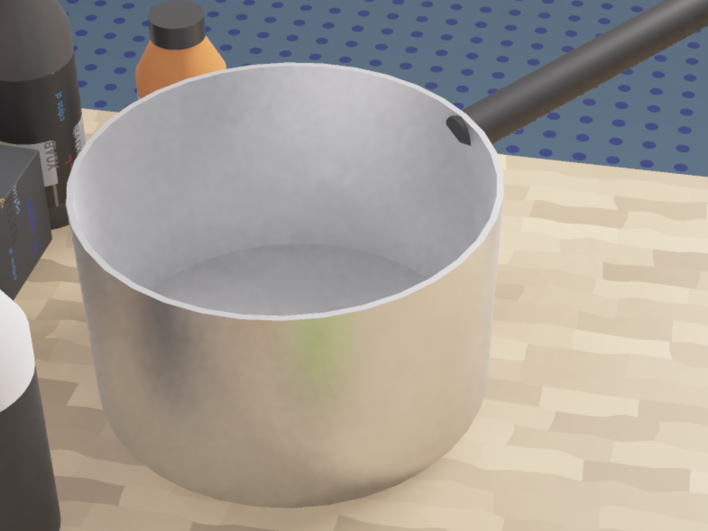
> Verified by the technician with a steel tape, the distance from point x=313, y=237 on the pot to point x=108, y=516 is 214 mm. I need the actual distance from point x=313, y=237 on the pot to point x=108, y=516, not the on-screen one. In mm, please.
214
